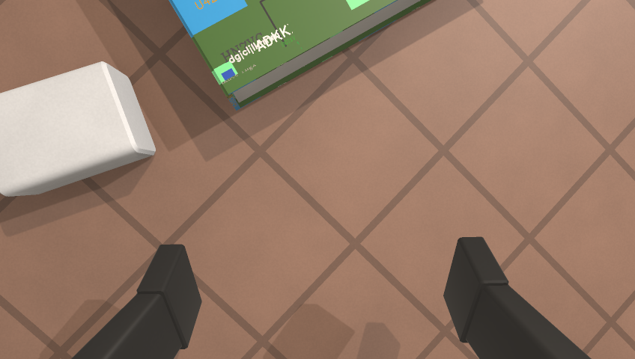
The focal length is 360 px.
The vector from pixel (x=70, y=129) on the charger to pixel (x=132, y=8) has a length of 5.6 centimeters.
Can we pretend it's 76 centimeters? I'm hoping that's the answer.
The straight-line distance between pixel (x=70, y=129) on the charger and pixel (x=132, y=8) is 5.6 centimeters.
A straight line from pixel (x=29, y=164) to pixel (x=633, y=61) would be 24.5 centimeters long.
